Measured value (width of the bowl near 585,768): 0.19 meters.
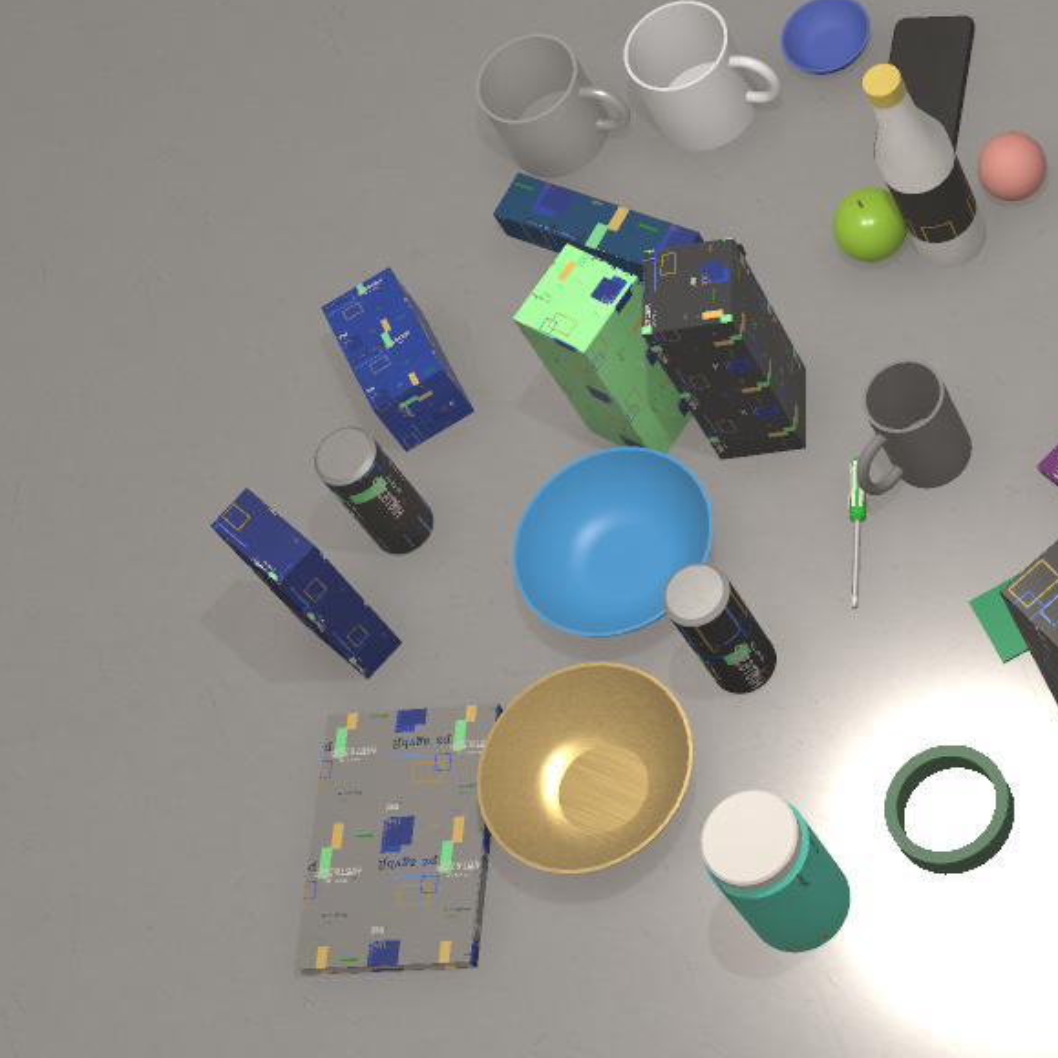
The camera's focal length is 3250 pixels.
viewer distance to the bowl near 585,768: 2.92 meters.
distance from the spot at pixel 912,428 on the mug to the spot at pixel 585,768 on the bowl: 0.42 meters.
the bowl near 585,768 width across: 0.19 meters.
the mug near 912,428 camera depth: 2.86 meters.
